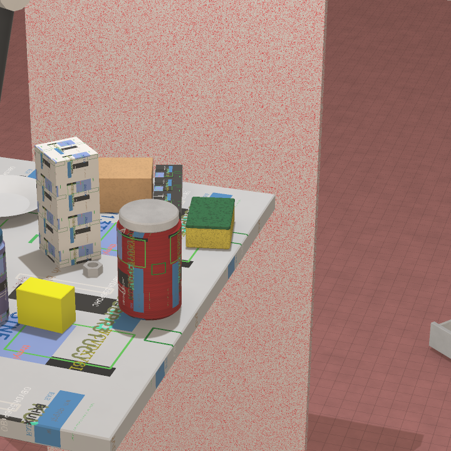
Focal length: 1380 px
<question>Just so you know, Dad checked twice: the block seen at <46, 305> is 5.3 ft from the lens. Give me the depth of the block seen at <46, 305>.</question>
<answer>5.3 ft</answer>
